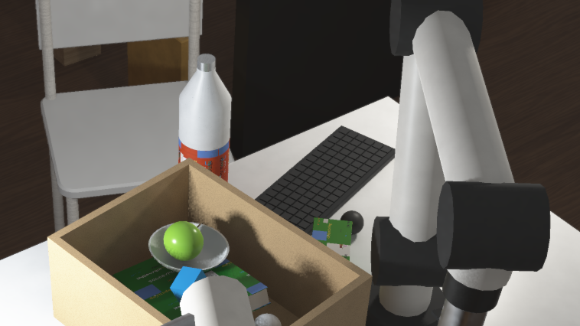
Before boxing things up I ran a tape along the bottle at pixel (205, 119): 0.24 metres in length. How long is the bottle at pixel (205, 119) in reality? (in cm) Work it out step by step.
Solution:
True span = 24.0 cm, as given
So the length is 24.0 cm.
